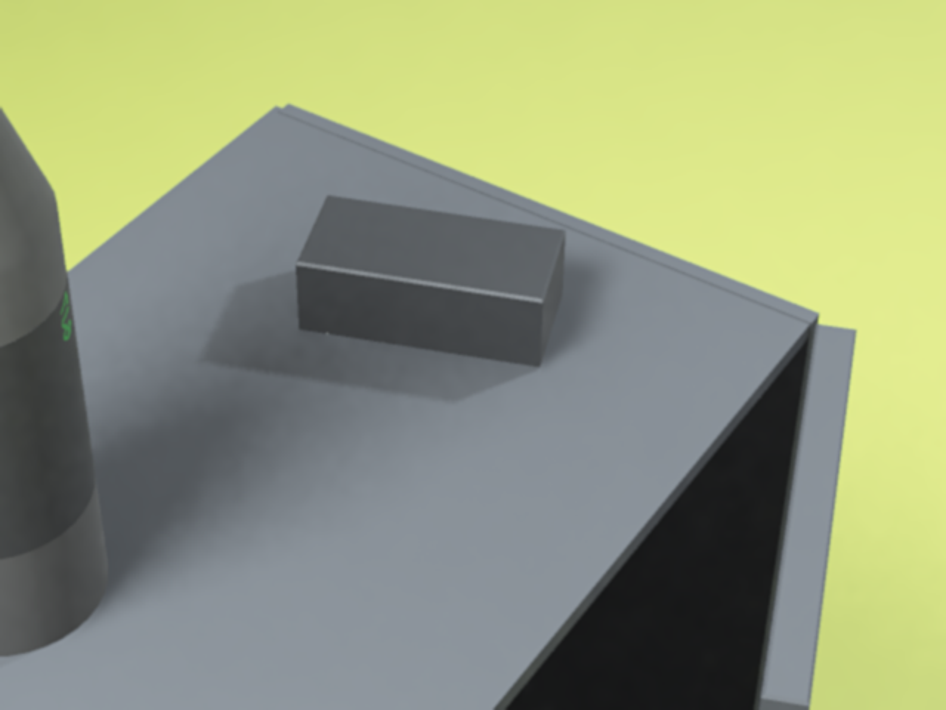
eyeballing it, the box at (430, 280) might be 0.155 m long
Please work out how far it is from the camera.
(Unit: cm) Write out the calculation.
Physical size ≈ 8.9 cm
Edges: (298, 259), (560, 300)
Size in pixels = √((560 - 298)² + (300 - 259)²) = 265 px
Focal length ≈ 2210 px
Depth = focal length · physical size / size in pixels = 2210 · 8.9 / 265 = 74.2 cm
